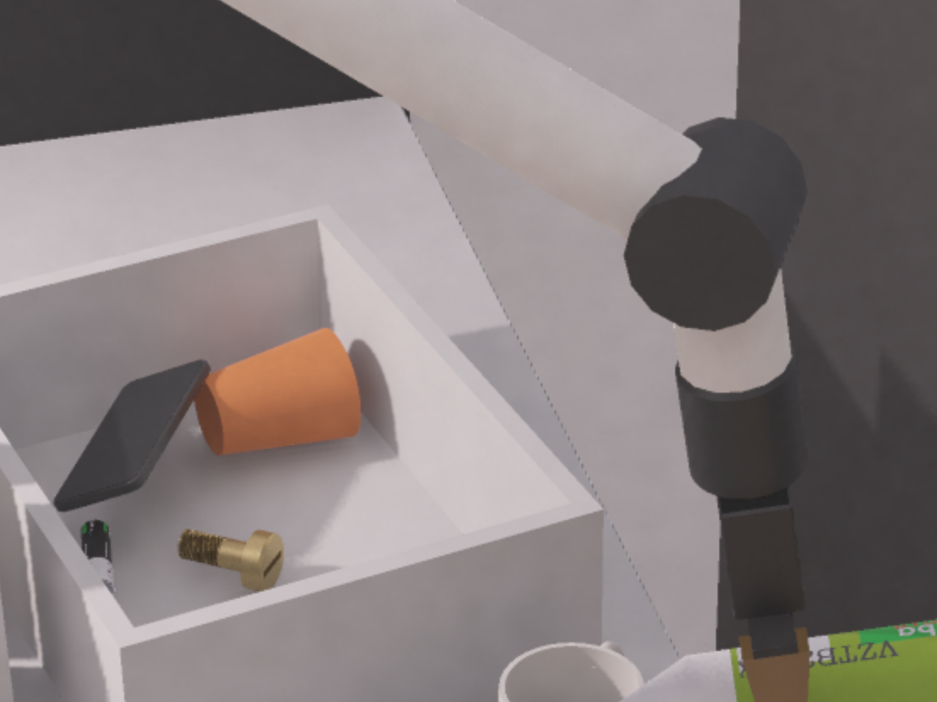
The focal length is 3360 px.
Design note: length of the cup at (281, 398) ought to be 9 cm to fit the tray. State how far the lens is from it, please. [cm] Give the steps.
True span ≈ 10.5 cm
Endpoints: (197, 417), (354, 378)
Apparent span = √((354 − 197)² + (417 − 378)²) = 162 px
Distance from the camera = focal length × true span ÷ apparent span = 3360 × 10.5 ÷ 162 = 217.8 cm
